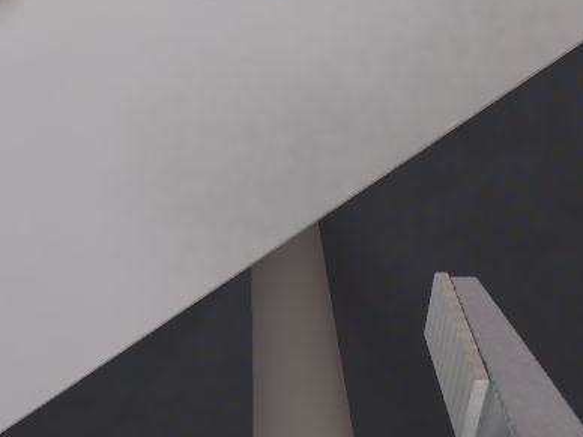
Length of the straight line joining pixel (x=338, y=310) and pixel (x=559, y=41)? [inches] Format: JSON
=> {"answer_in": 41.4}
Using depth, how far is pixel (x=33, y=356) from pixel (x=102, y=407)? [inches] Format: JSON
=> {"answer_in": 44.1}
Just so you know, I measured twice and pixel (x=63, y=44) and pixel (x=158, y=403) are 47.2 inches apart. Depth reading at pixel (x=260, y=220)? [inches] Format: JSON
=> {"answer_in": 11.2}
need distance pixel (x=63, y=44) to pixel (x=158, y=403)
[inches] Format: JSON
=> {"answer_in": 47.2}
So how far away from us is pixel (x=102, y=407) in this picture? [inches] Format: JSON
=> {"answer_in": 53.9}
